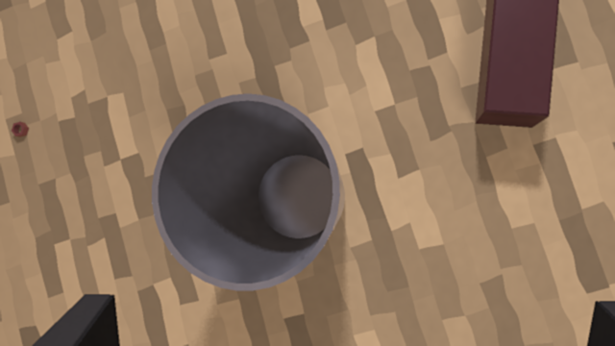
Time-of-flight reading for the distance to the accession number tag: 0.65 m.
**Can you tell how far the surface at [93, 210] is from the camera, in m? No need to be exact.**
Approximately 0.36 m.

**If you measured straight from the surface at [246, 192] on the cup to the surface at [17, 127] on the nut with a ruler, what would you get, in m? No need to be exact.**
About 0.19 m.

